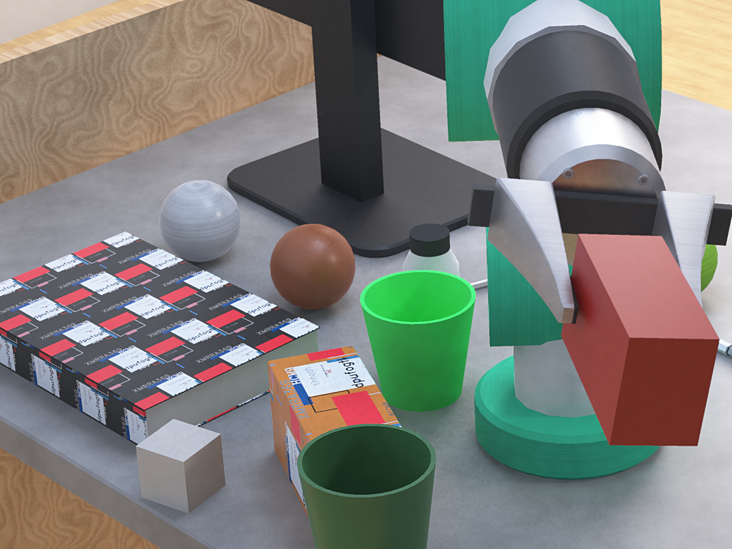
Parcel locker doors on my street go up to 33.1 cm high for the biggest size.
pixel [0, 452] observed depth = 208.4 cm.
